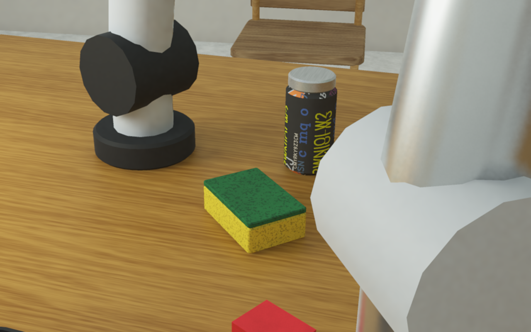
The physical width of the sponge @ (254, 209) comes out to 7.6 cm.
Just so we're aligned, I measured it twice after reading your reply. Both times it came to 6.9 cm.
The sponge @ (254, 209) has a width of 6.9 cm.
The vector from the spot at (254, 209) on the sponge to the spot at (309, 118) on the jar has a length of 14.4 cm.
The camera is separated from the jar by 73.9 cm.
